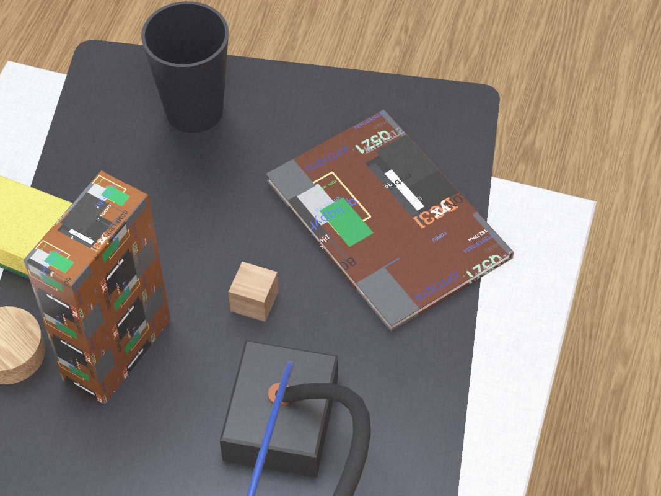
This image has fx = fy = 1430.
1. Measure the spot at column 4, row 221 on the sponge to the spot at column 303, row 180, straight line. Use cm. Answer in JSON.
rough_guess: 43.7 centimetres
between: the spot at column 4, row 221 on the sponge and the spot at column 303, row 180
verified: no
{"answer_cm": 25.2}
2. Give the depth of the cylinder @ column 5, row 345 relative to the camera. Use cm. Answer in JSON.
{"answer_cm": 111.9}
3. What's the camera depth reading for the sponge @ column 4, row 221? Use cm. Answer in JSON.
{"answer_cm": 116.9}
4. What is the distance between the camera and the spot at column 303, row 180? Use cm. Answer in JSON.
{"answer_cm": 122.3}
